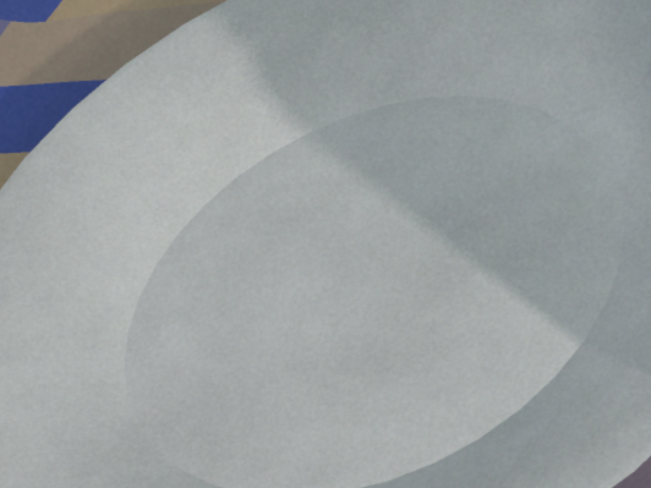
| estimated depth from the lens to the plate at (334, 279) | 48.5 cm. |
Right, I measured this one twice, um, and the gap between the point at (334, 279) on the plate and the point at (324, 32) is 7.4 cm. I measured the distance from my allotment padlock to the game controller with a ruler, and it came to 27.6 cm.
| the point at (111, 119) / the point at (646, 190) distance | 13.6 cm. |
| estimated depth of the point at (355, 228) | 49.7 cm. |
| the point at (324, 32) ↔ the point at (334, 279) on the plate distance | 7.4 cm. |
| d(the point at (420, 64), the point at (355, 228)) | 4.7 cm. |
